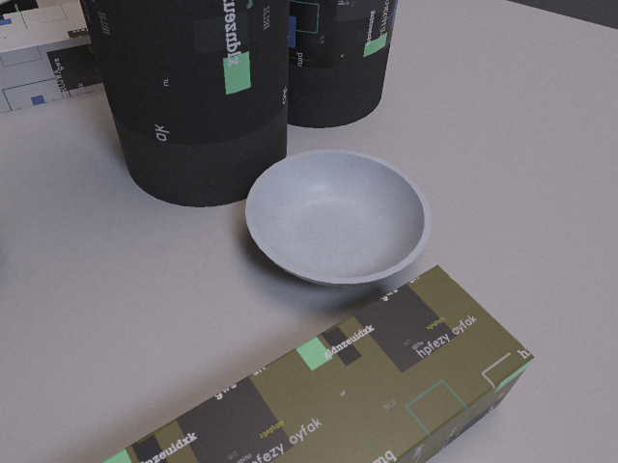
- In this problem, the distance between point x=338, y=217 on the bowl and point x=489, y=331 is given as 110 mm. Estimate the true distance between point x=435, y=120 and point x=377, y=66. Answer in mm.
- 56 mm
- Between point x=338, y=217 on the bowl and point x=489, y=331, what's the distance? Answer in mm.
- 110 mm
